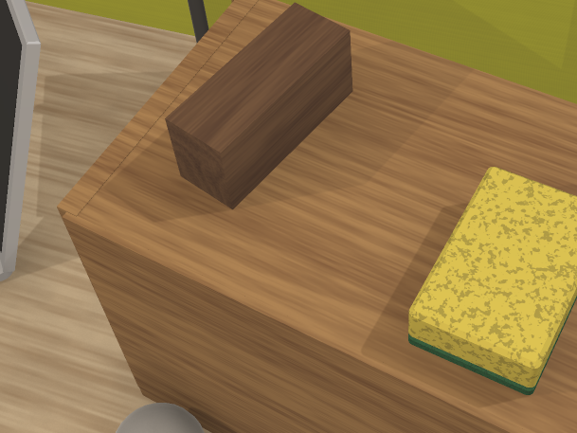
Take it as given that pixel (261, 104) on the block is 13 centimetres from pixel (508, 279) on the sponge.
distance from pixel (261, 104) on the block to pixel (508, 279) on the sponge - 13 centimetres
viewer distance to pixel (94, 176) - 47.6 centimetres
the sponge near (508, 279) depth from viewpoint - 39.6 centimetres
